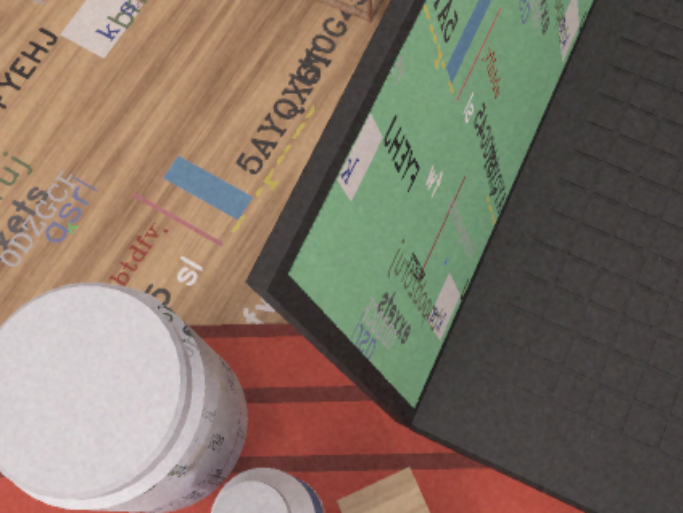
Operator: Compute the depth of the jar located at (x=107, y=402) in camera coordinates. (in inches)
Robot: Approximately 14 inches.
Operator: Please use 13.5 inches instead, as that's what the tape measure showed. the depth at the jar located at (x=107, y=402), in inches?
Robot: 13.5 inches.
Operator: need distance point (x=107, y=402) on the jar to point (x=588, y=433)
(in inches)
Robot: Approximately 9.2 inches.
